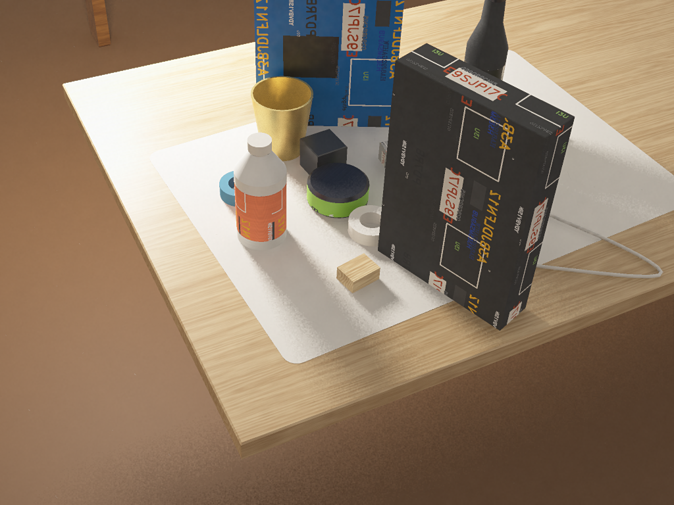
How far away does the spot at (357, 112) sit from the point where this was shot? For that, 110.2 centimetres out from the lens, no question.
110.2 centimetres.
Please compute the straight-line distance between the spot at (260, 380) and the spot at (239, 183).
19.7 centimetres.
